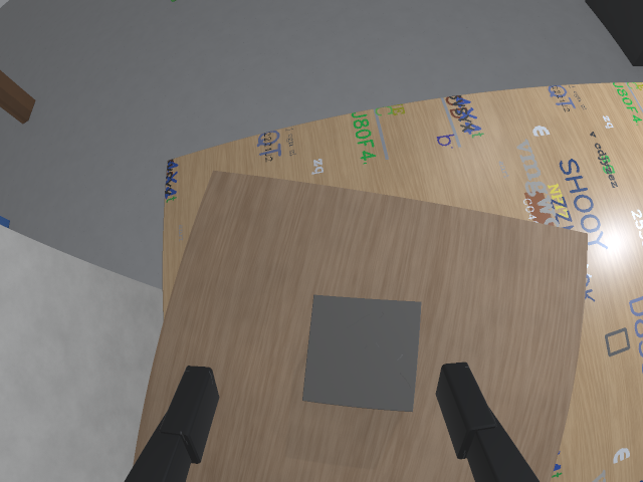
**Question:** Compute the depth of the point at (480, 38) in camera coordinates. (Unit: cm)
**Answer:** approximately 111.6 centimeters

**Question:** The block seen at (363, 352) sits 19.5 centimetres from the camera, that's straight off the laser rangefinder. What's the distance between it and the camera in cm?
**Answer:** 19.5 centimeters

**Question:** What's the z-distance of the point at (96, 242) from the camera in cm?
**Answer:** approximately 116.9 centimeters

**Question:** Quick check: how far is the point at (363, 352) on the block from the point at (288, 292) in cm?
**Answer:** approximately 9.8 centimeters

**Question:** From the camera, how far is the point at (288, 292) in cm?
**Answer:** approximately 27.8 centimeters

